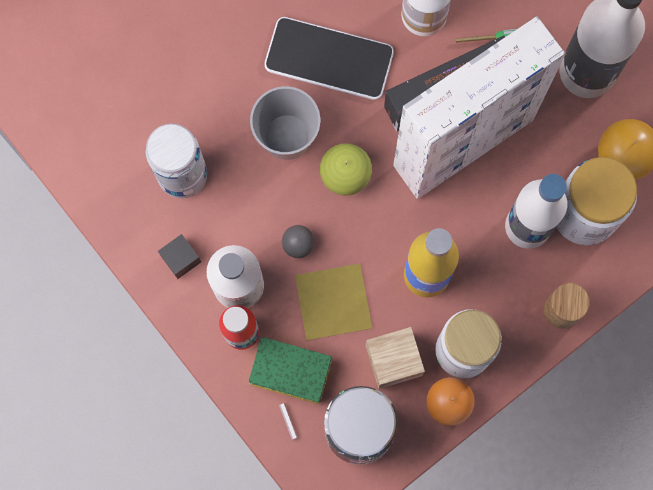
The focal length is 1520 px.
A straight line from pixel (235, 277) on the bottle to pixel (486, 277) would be 0.35 meters long.
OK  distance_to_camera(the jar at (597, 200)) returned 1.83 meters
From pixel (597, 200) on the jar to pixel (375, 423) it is 0.38 meters.
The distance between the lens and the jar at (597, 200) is 1.83 meters.
